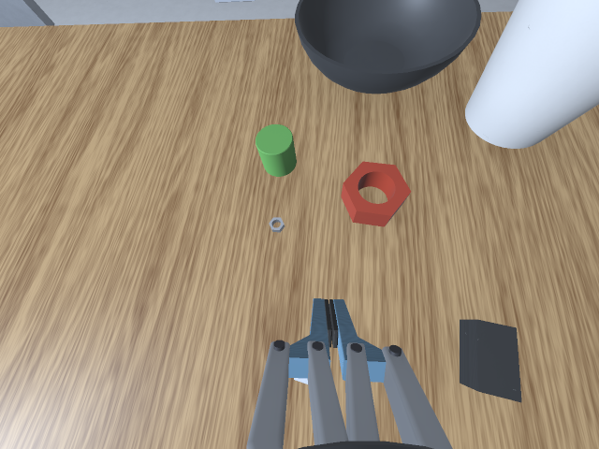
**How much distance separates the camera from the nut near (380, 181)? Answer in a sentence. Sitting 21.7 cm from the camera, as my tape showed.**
The z-distance from the camera to the nut near (380, 181) is 21.7 cm.

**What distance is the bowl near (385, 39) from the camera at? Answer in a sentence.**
Seen from the camera, the bowl near (385, 39) lies at a depth of 29.2 cm.

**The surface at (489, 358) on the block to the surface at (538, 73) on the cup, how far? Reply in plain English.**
Straight-line distance, the surface at (489, 358) on the block to the surface at (538, 73) on the cup: 19.2 cm.

